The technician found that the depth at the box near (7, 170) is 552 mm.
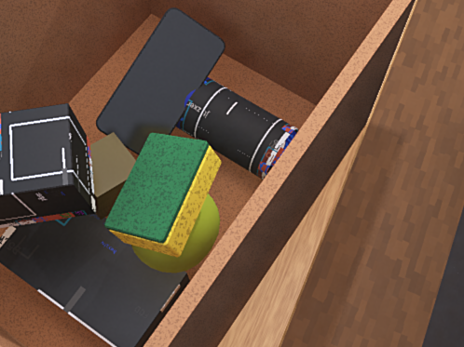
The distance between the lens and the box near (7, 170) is 552 mm.
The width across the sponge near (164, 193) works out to 79 mm.
